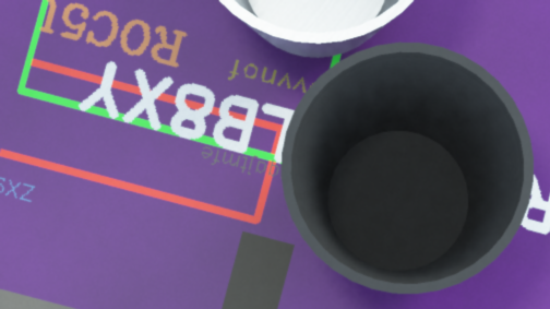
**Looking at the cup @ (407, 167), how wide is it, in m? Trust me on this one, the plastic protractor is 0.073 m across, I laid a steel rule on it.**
Around 0.076 m.

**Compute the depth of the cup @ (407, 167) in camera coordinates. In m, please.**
Around 0.768 m.

